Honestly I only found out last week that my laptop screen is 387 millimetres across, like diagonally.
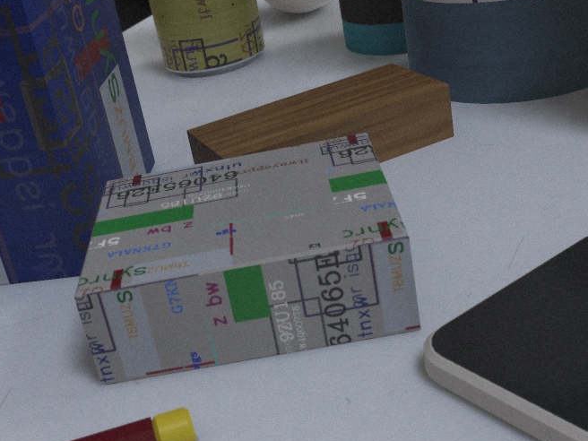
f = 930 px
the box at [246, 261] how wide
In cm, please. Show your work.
Distance ≈ 22.8 cm
Edge pixels: (77, 286), (405, 229)
Apparent span = √((405 − 77)² + (286 − 229)²) = 333 px
Real span = distance × apparent span ÷ focal length = 22.8 × 333 ÷ 930 = 8.2 cm
